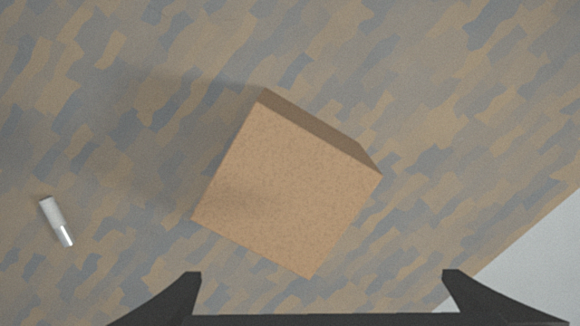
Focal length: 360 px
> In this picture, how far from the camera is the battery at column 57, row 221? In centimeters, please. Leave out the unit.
29
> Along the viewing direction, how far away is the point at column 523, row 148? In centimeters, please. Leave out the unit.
28
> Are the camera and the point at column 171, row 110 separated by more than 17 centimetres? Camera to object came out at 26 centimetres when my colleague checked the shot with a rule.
Yes
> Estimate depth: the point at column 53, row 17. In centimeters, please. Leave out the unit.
24
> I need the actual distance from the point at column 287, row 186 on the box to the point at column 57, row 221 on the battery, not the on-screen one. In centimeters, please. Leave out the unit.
20
